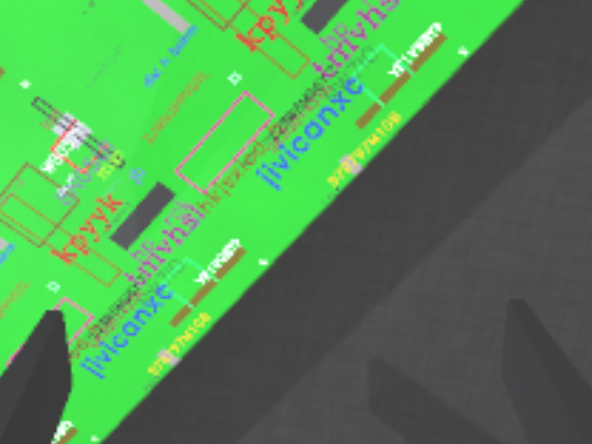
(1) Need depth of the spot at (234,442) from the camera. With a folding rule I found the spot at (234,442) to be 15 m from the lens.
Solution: It looks closer to 0.259 m, so I'd double-check that 15 m.
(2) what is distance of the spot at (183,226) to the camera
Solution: 0.191 m
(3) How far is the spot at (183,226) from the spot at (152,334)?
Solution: 0.03 m
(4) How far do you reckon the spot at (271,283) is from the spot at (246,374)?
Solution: 0.031 m
